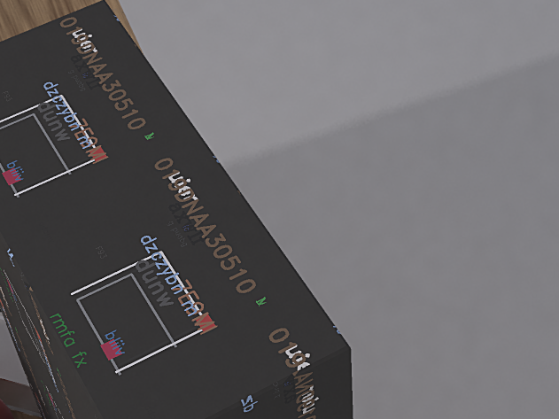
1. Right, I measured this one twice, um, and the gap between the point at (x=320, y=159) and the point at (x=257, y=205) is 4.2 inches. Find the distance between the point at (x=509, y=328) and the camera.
63.2 inches
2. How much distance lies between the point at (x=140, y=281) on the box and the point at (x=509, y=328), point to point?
50.2 inches
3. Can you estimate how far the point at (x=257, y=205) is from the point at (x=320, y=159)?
4.2 inches
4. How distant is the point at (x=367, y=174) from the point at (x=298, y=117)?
5.2 inches
